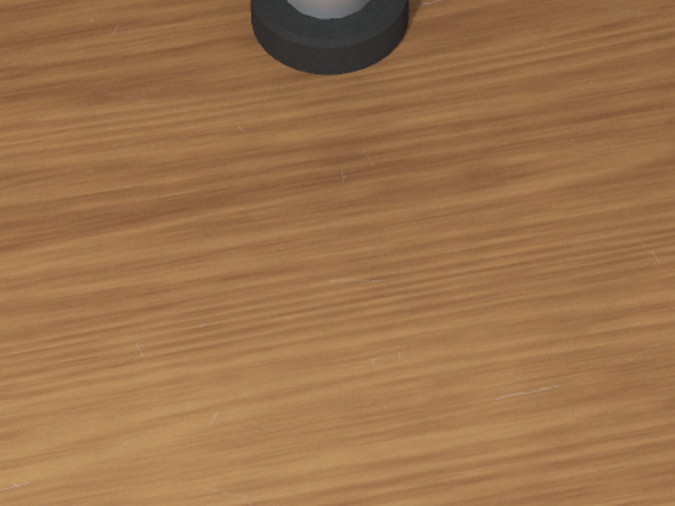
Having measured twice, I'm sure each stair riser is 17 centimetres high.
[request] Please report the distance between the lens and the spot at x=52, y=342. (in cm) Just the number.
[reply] 356
